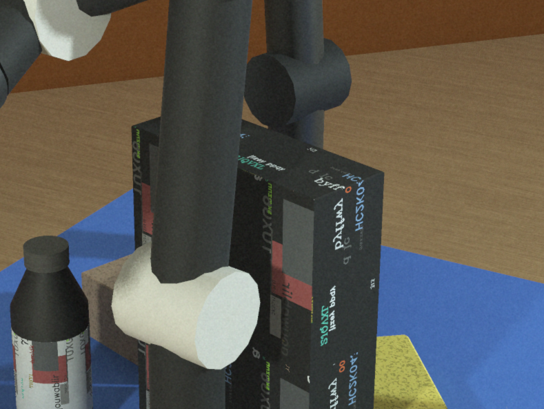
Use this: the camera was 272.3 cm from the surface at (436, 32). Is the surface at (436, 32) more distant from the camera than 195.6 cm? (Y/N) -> Y
